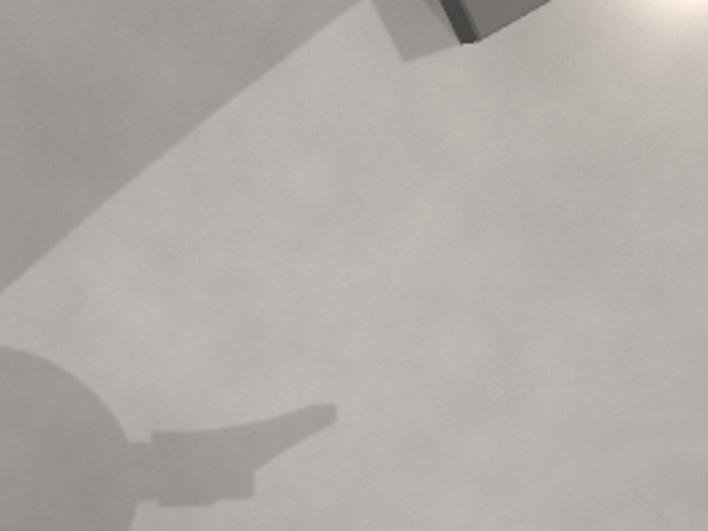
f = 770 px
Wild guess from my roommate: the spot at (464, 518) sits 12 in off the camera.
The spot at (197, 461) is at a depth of 9 in.
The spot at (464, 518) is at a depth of 9 in.
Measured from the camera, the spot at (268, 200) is 8 in away.
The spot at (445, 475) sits 9 in from the camera.
